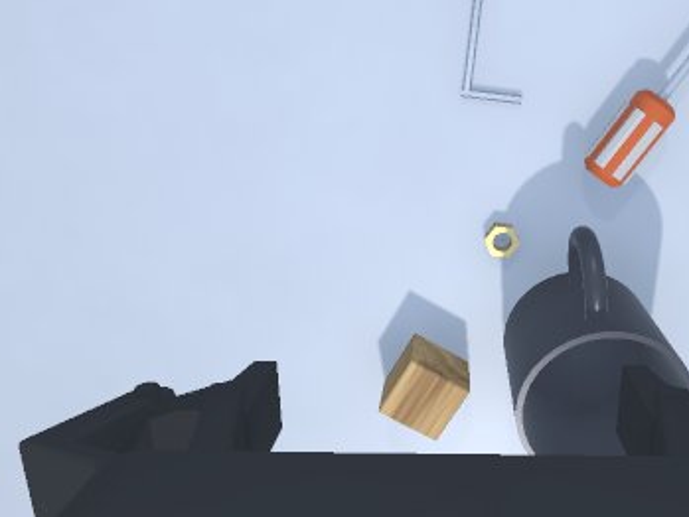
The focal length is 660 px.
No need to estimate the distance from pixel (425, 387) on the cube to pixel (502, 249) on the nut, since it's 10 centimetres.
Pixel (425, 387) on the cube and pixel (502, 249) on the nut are 10 centimetres apart.
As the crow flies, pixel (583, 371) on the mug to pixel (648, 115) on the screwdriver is 18 centimetres.
